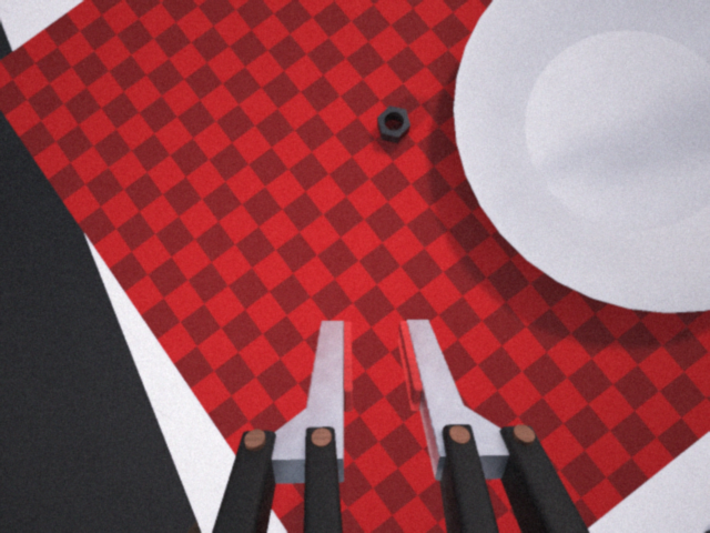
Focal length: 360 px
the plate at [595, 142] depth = 0.196 meters.
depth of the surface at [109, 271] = 0.205 meters.
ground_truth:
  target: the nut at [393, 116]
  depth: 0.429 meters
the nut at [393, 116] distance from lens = 0.429 meters.
